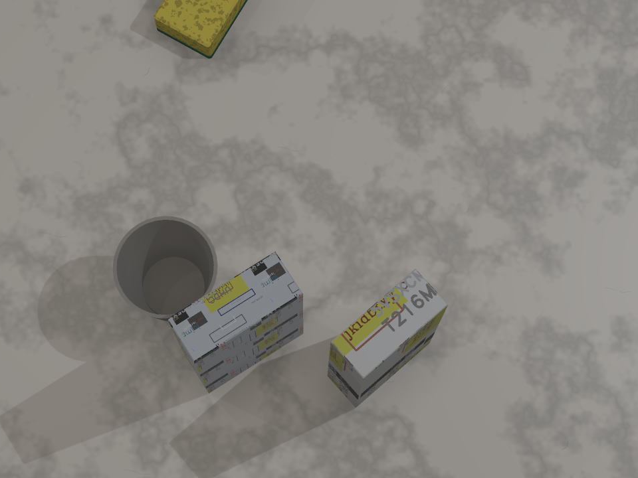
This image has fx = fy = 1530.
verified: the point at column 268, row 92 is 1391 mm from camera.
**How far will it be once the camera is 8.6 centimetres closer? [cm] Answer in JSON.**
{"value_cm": 130.5}

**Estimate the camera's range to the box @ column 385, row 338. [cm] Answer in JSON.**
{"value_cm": 115.5}

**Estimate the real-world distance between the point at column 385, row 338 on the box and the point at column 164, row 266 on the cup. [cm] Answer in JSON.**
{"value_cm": 27.4}

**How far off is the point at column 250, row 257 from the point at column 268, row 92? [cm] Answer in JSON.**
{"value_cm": 15.4}

